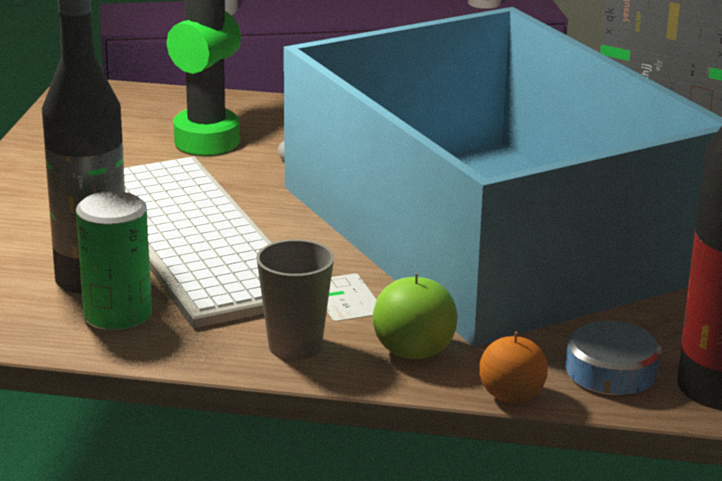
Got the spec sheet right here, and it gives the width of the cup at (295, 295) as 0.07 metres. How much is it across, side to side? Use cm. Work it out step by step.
Physical size = 7.0 cm, as given
Answer: 7.0 cm
